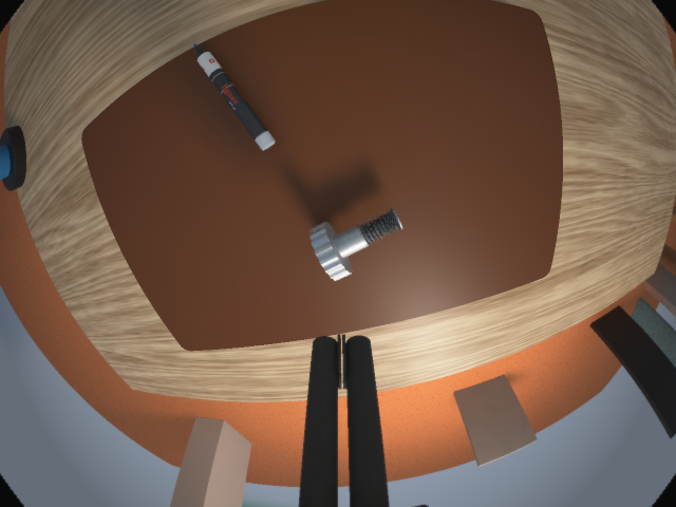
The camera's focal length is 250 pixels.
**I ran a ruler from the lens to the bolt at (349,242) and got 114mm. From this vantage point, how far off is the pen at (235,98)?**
93mm.

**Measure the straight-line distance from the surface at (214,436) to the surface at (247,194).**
1529mm.

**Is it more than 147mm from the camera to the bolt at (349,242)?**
No.

